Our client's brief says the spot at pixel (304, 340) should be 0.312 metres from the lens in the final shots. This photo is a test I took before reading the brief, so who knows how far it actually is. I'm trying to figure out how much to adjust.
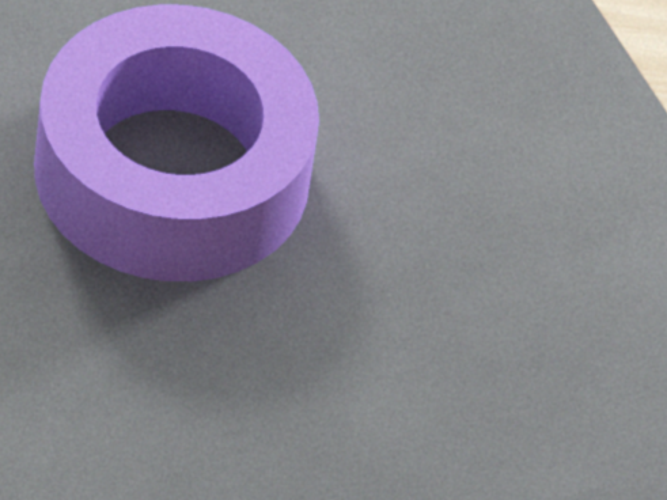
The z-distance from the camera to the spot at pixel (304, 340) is 1.156 metres.
